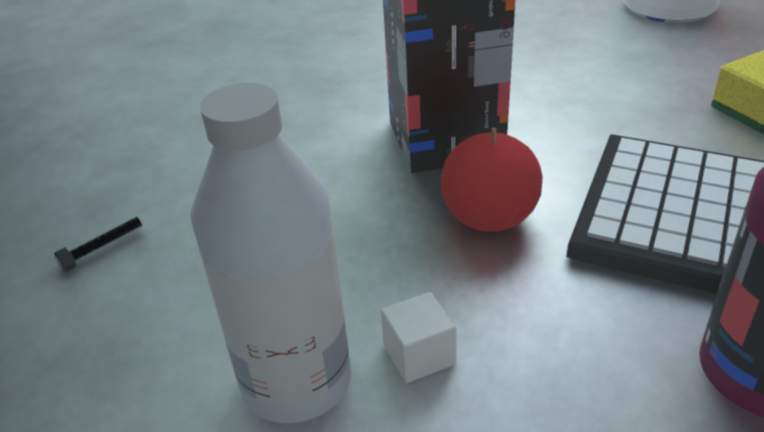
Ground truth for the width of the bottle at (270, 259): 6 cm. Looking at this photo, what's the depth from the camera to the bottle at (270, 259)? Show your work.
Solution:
Physical size = 6.0 cm (your figure)
Opposite edges: (203, 262), (334, 243)
Size in pixels = sqrt((334 - 203)^2 + (262 - 243)^2) = 132 px
Focal length ≈ 720 px
Distance = focal length * physical size / size in pixels = 720 * 6.0 / 132 = 32.7 cm
